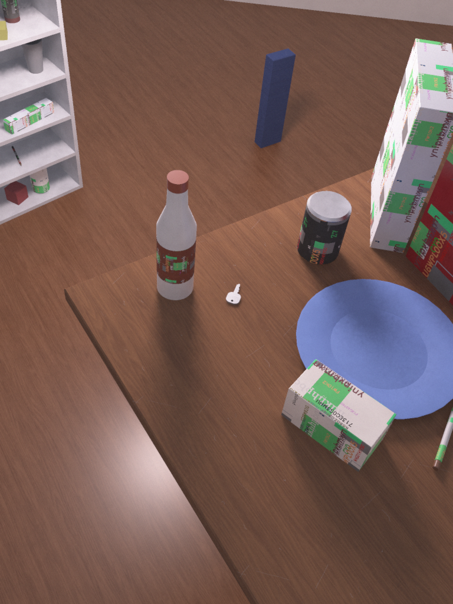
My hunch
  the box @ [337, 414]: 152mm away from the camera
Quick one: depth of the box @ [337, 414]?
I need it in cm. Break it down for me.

Actual span ≈ 9.4 cm
Edge pixels: (316, 440), (356, 386)
Apparent span = √((356 - 316)² + (440 - 386)²) = 67 px
Focal length ≈ 650 px
Distance = focal length × actual span / apparent span = 650 × 9.4 / 67 = 91.2 cm
